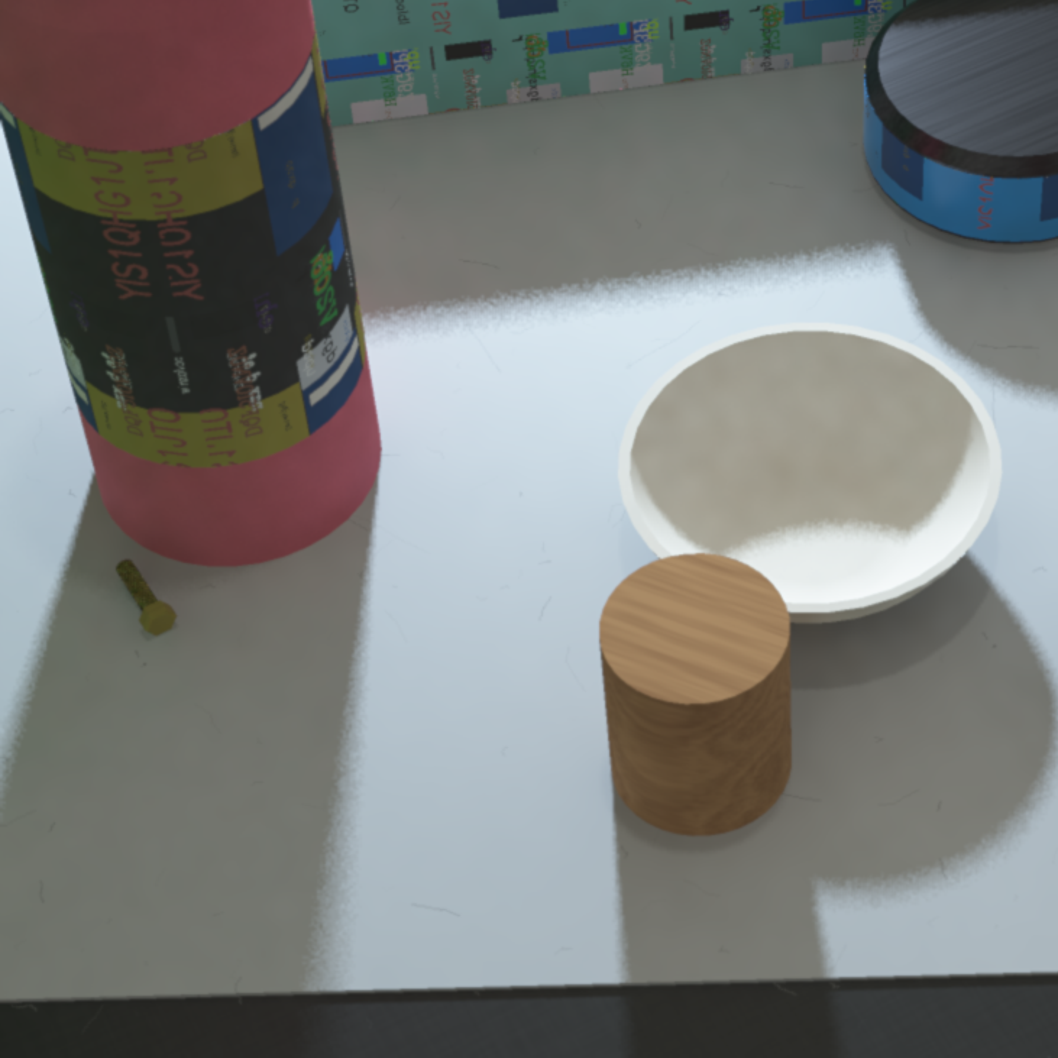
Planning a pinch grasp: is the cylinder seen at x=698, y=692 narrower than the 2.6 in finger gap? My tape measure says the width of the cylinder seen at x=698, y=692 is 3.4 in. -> no
